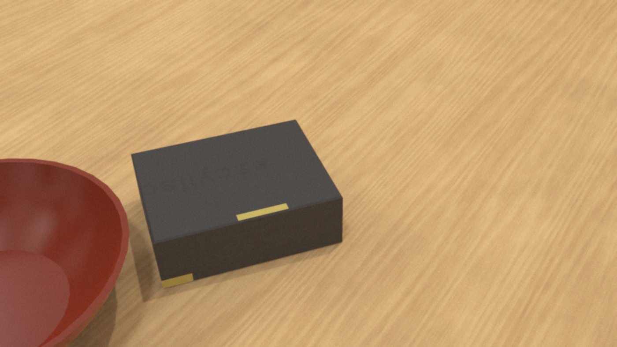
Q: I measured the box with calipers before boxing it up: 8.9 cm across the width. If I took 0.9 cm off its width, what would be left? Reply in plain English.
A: Going by the figure you gave, it's 8 cm.
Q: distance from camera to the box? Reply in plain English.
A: The camera is 33.2 cm from the box.
